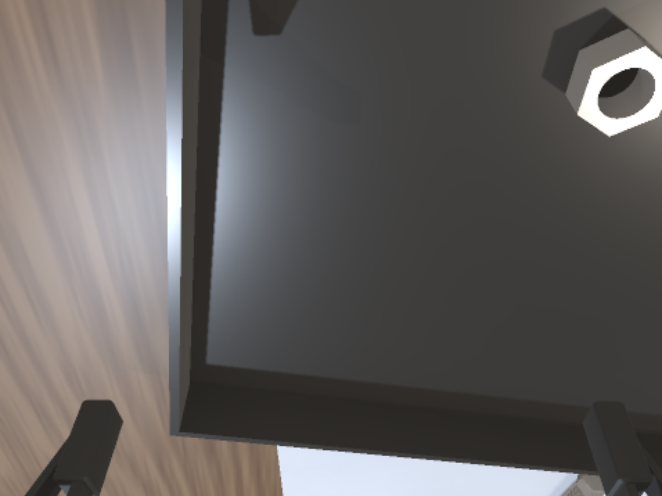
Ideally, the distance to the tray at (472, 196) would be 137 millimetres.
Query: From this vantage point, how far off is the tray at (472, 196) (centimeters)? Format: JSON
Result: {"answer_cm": 16.3}
